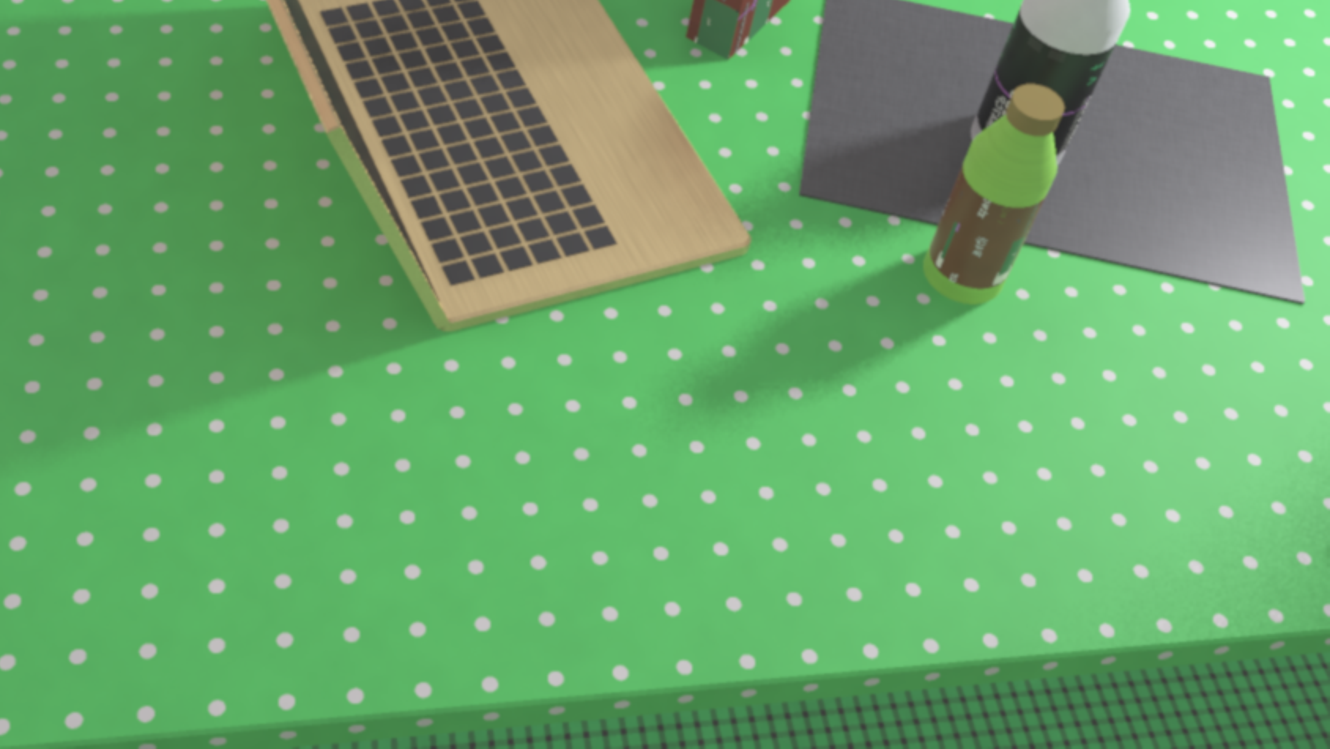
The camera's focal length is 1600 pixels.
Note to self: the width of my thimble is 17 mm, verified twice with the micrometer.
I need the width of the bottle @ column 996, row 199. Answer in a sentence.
That'd be about 51 mm.

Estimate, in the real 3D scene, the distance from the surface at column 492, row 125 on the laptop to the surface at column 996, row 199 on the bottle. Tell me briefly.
Just about 329 mm.

